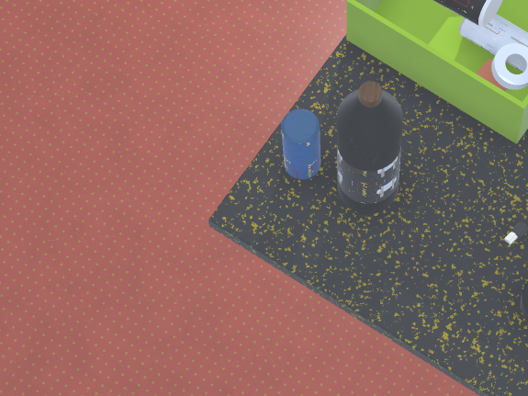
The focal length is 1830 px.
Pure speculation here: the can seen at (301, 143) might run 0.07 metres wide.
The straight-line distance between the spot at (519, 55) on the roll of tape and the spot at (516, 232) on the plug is 0.26 metres.
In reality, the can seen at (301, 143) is 0.05 metres wide.
